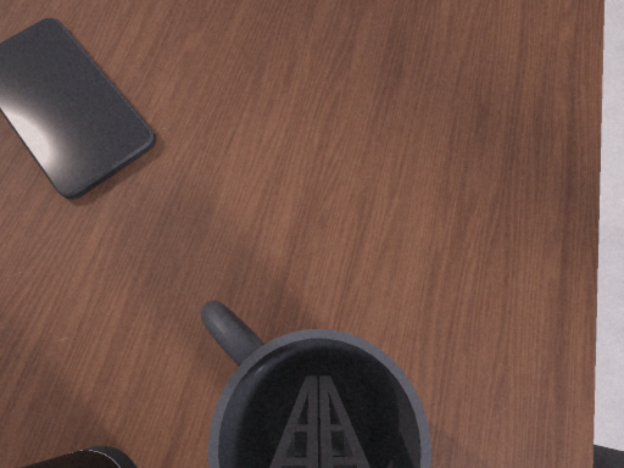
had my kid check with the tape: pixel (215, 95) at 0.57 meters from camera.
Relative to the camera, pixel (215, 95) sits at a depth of 0.57 meters.
